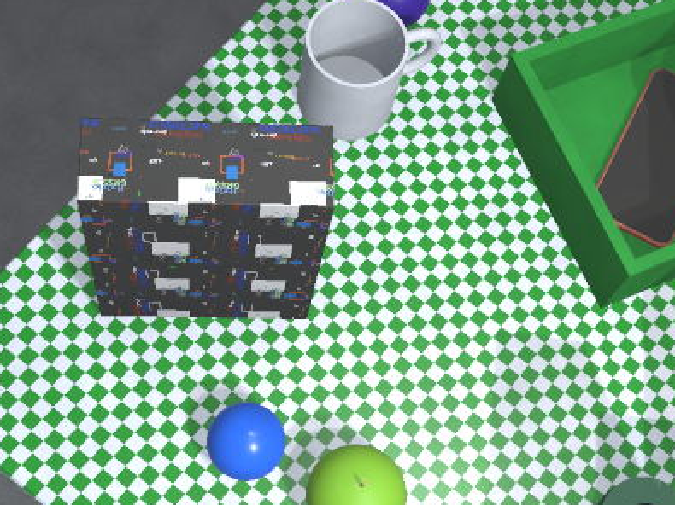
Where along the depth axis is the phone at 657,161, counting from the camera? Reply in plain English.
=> 1.088 m, roughly.
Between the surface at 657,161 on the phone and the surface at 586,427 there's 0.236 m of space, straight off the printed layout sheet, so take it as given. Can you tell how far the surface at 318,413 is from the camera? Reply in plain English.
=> The camera is 0.993 m from the surface at 318,413.
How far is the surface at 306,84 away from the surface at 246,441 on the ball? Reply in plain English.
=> I get 0.291 m.
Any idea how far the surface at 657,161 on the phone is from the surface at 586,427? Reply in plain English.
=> 0.236 m
